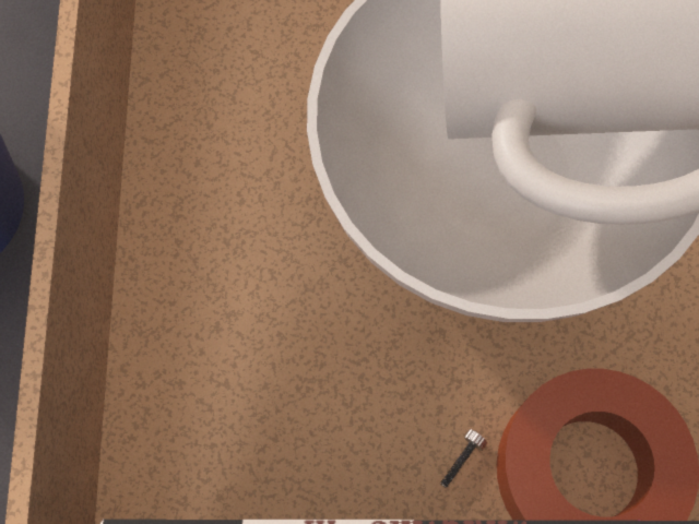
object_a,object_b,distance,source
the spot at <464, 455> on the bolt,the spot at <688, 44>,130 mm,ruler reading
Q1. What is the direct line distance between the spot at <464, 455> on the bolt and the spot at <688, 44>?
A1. From what you told me, 130 mm.

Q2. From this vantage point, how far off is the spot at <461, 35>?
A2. That's 244 mm.

